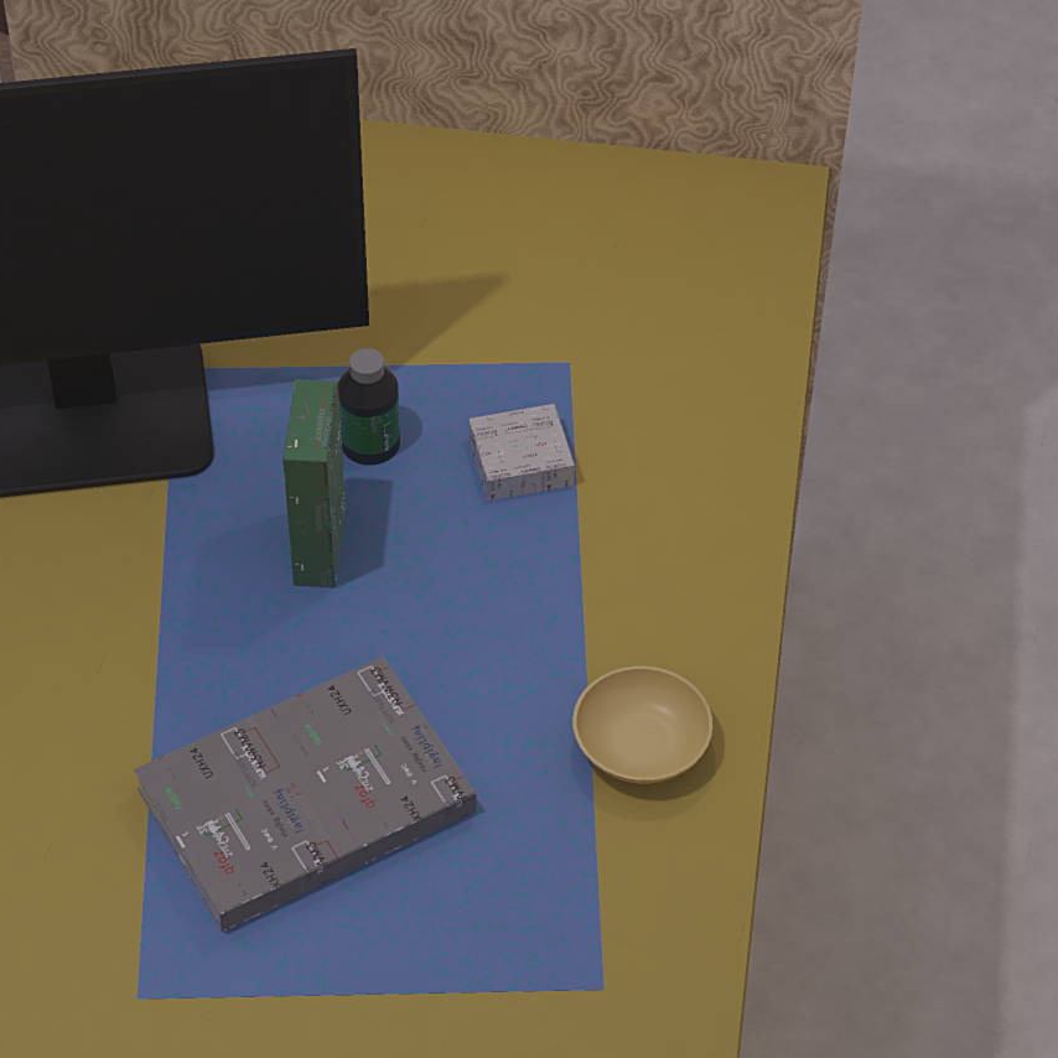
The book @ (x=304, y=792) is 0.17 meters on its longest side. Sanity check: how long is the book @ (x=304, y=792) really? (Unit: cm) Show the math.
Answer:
Real size = 17.0 cm (given)
There's nothing to calculate: the length is 17.0 cm.
